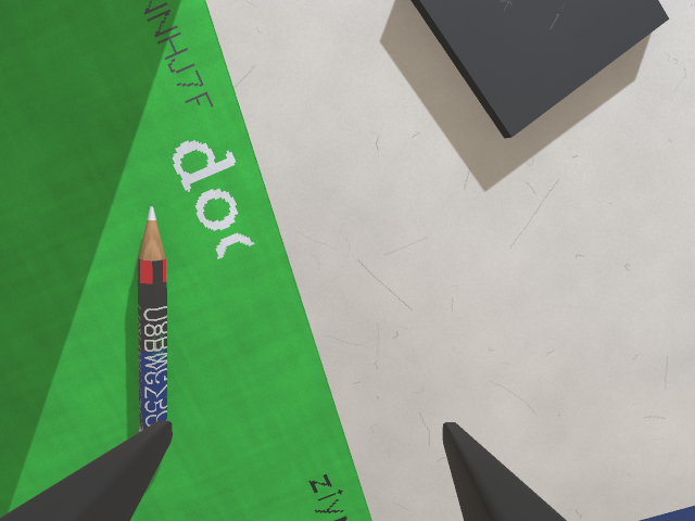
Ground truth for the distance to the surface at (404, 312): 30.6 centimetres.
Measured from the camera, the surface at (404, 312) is 30.6 centimetres away.
